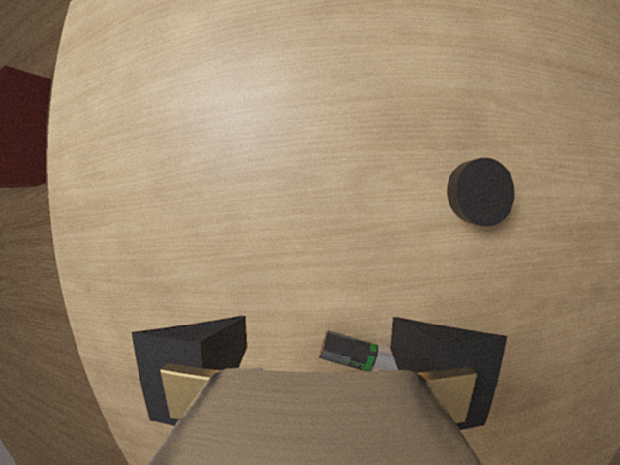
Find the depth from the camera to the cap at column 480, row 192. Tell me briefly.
166 millimeters, roughly.
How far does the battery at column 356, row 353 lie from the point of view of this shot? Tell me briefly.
Looks like 188 millimeters.
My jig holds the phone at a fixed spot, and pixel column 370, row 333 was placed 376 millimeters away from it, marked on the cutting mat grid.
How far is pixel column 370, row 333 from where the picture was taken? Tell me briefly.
It's 376 millimeters away.
